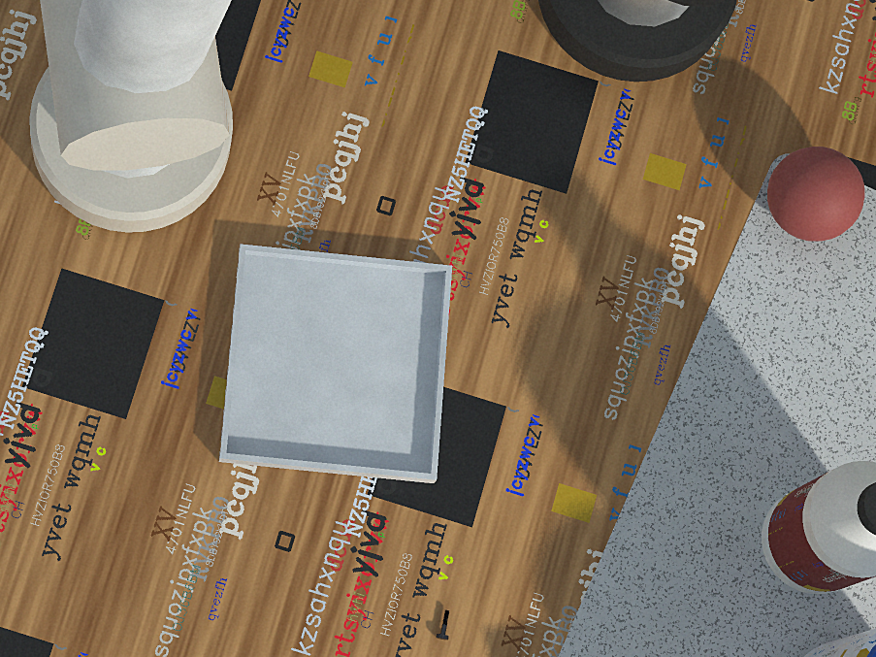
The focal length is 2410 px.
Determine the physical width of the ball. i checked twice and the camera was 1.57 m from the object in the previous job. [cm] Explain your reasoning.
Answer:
Depth ≈ 142.4 cm
Opposite edges: (767, 194), (864, 194)
Apparent size = 864 - 767 = 97 px
Real size = depth × apparent size / focal length = 142.4 × 97 / 2410 = 5.7 cm
